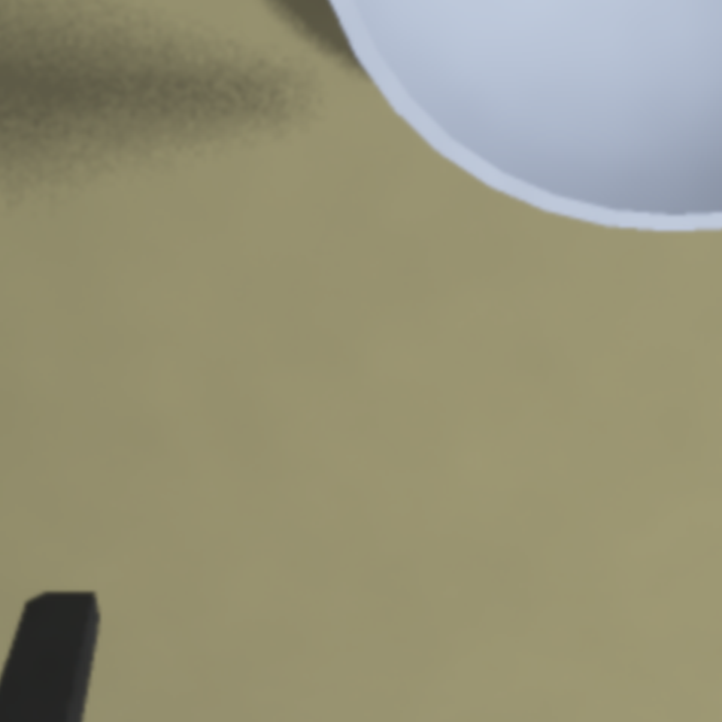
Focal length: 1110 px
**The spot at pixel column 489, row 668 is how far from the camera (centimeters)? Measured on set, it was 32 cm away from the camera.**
You said it's 32 cm.

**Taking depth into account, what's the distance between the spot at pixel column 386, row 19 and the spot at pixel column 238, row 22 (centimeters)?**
Straight line: 4.3 cm.

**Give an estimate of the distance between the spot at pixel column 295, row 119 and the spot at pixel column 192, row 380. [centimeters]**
7 cm

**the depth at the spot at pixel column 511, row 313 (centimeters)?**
It's 23.8 cm away.

